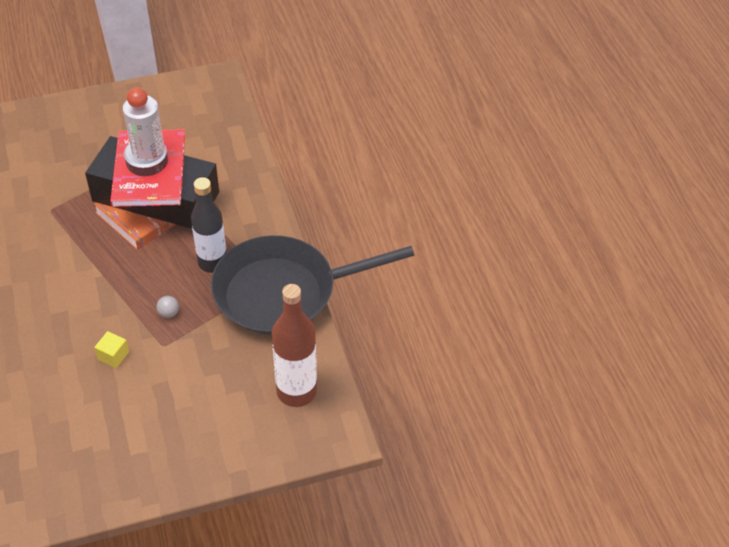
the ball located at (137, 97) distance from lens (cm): 214
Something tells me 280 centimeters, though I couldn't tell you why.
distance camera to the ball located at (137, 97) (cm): 214
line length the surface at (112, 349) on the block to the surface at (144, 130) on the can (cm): 43
